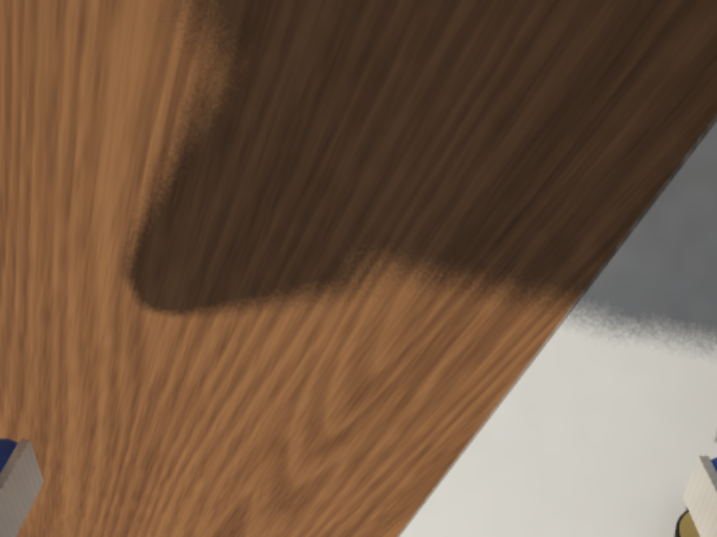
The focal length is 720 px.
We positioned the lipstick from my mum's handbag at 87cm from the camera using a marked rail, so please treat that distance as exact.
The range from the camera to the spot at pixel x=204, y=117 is 9cm.
